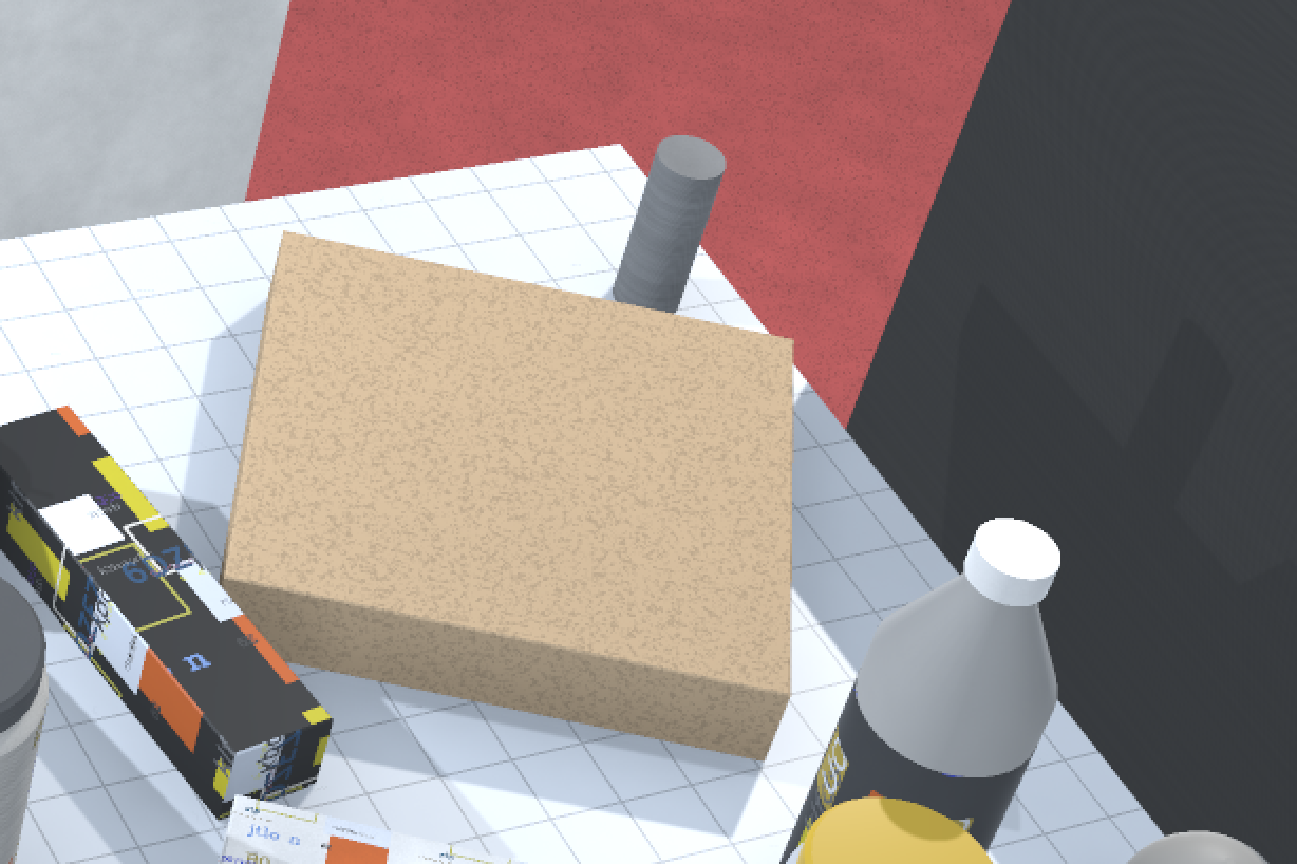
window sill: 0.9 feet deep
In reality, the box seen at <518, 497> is 0.7 feet wide.
